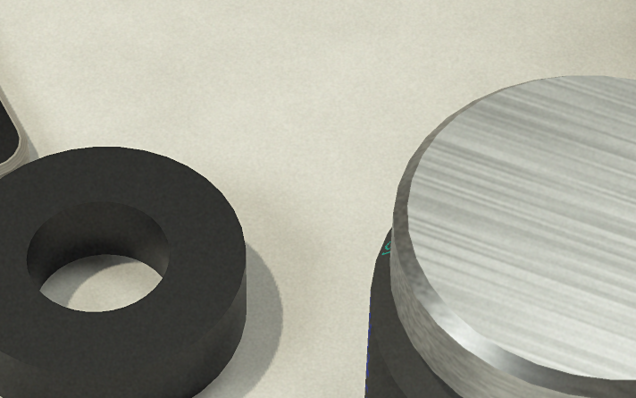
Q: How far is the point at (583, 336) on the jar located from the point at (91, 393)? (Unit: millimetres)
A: Roughly 187 mm
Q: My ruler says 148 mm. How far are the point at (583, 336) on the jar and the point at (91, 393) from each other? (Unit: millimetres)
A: 148 mm
